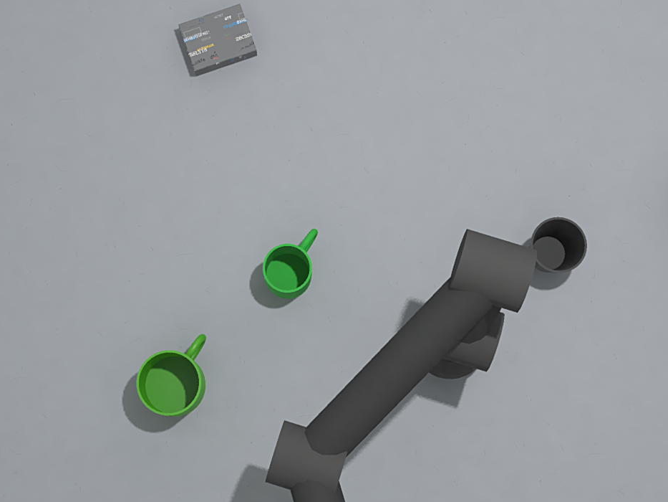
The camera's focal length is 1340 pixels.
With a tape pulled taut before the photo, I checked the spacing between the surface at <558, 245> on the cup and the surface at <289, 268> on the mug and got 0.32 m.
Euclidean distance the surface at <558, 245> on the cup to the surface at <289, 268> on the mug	0.32 m
